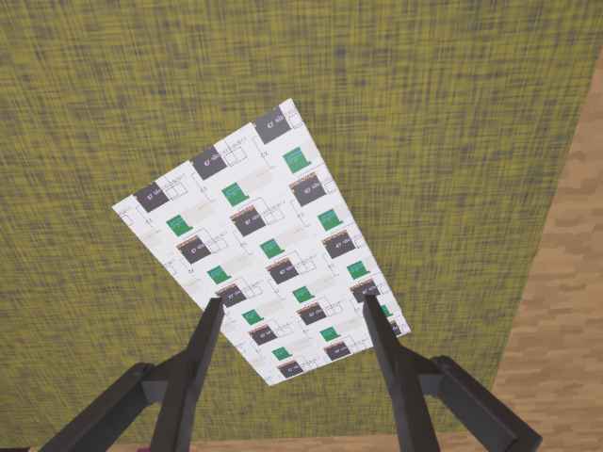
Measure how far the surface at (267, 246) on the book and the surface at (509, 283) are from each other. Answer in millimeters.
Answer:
261
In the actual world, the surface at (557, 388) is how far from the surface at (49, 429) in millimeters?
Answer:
2262
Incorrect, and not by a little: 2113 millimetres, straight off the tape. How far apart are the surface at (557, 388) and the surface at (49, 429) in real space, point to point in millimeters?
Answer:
2113
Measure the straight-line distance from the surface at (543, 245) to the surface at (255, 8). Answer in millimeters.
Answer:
1414
